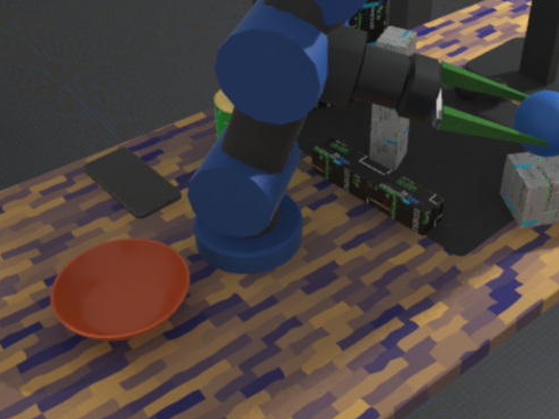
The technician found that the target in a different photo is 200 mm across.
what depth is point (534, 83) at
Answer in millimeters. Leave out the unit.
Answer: 1250
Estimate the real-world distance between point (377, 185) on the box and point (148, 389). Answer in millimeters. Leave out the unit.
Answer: 375
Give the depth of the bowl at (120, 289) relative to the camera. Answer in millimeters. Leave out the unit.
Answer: 947
